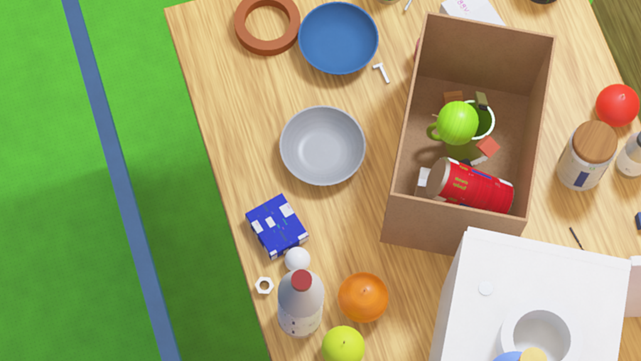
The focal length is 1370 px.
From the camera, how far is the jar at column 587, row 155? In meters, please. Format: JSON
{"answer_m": 2.08}
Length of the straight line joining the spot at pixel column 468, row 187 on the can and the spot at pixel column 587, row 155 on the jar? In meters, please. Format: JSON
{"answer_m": 0.2}
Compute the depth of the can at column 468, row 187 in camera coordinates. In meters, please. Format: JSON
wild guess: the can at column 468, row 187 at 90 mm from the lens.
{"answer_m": 2.04}
